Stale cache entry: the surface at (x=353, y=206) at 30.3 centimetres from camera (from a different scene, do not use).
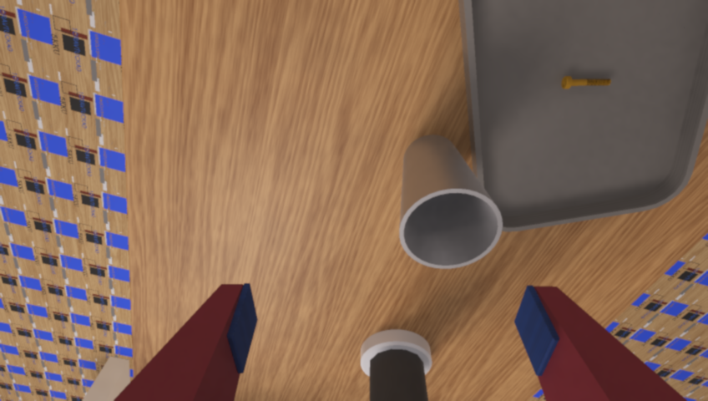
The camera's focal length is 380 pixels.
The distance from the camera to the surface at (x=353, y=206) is 37.2 centimetres.
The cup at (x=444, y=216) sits 31 centimetres from the camera.
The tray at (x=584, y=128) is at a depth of 31.6 centimetres.
